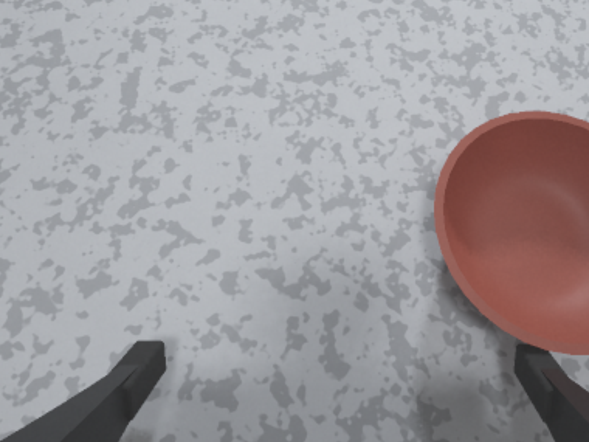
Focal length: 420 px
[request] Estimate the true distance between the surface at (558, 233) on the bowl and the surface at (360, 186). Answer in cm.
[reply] 7.4cm
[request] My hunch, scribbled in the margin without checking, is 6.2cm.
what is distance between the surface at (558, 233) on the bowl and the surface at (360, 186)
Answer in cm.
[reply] 7.4cm
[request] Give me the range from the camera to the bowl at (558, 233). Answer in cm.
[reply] 14cm
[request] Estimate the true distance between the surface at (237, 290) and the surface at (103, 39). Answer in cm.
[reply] 12.1cm
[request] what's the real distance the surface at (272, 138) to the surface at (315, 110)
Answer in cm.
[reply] 2.1cm
